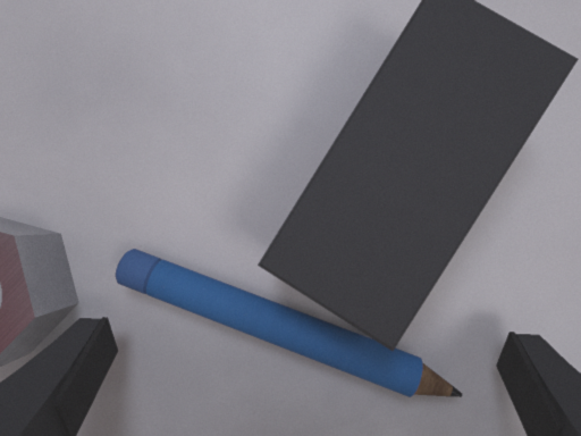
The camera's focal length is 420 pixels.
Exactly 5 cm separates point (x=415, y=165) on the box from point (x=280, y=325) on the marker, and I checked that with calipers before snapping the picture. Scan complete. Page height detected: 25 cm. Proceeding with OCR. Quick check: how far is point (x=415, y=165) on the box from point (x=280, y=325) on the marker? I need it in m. I'll go with the given 0.05 m.
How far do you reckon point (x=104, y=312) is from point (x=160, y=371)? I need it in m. I get 0.022 m.
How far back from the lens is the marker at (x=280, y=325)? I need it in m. Depth: 0.103 m.
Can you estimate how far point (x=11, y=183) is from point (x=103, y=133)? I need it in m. Straight line: 0.03 m.
